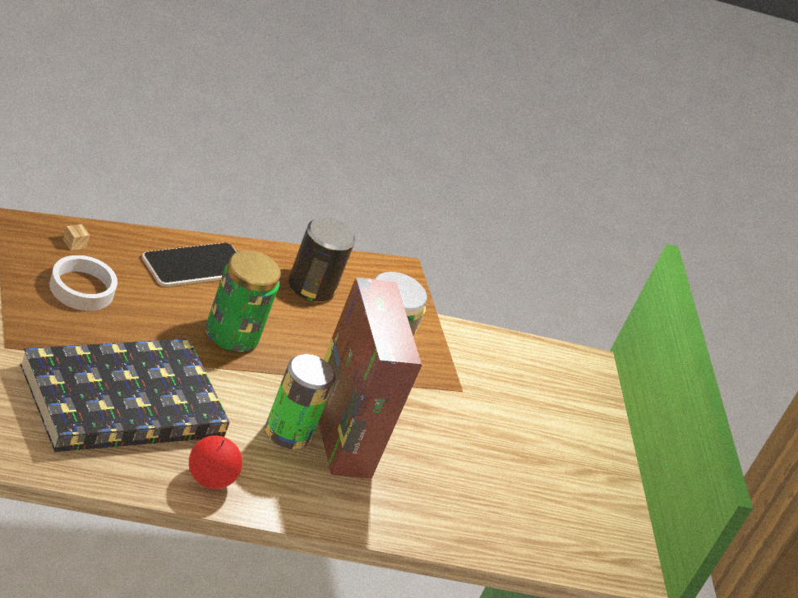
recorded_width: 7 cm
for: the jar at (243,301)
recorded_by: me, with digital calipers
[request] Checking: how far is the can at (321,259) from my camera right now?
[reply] 241 cm
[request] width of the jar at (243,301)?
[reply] 7 cm
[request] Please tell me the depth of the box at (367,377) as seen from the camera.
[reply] 213 cm
